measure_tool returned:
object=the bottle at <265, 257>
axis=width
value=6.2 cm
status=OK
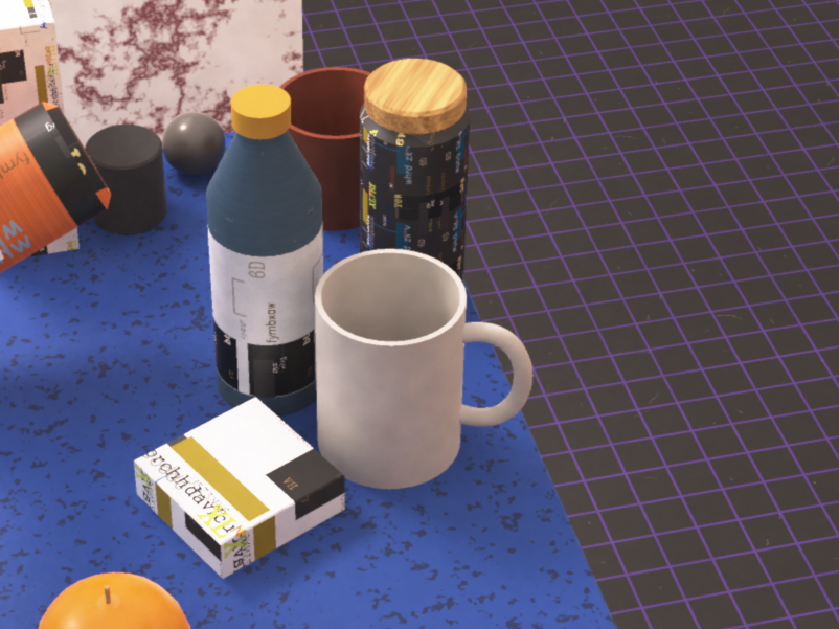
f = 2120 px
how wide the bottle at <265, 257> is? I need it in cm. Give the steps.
Physical size = 6.2 cm, as given
Answer: 6.2 cm
